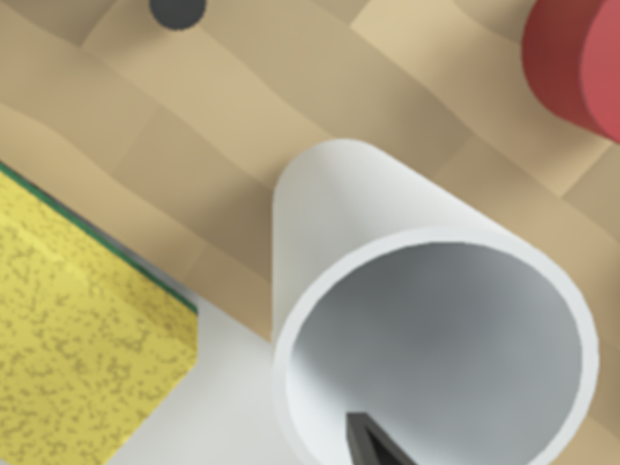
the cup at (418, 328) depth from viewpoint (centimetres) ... 22.3
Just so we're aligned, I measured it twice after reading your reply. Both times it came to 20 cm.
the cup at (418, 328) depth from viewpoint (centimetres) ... 20
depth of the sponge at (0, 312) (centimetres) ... 20.1
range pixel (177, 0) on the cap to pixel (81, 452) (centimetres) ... 13.3
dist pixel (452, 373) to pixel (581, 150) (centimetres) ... 9.7
